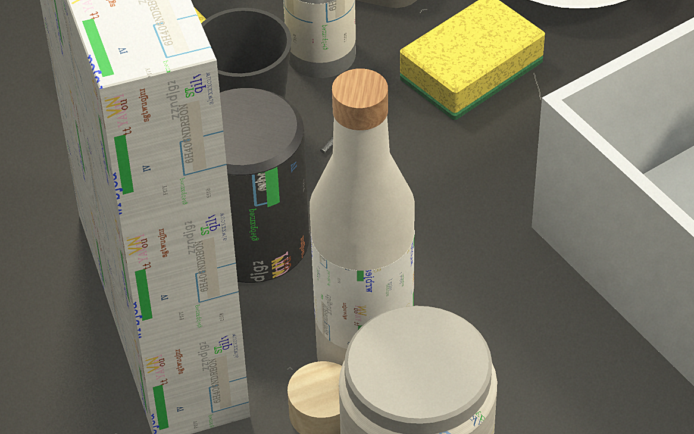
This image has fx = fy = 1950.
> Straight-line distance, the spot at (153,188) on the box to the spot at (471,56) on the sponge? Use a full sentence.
From the spot at (153,188) on the box to the spot at (471,56) on the sponge it is 39.7 cm.
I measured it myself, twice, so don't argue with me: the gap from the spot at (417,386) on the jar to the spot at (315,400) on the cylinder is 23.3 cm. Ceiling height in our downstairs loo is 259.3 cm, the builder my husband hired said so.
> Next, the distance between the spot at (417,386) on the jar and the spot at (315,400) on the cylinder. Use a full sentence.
The spot at (417,386) on the jar and the spot at (315,400) on the cylinder are 23.3 cm apart.
